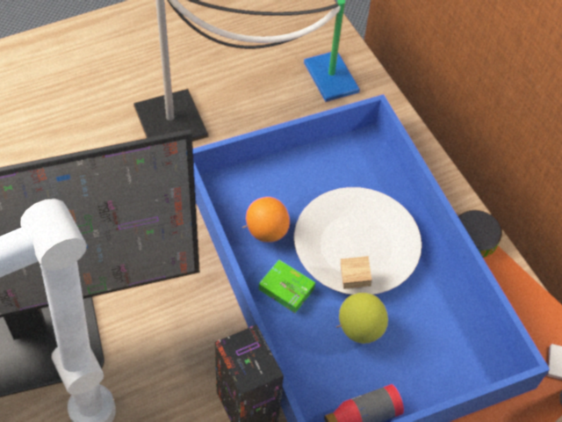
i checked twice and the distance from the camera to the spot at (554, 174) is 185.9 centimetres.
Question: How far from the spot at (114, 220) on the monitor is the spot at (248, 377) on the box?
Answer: ~28.9 centimetres

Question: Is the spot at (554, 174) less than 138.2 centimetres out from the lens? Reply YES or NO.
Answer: NO

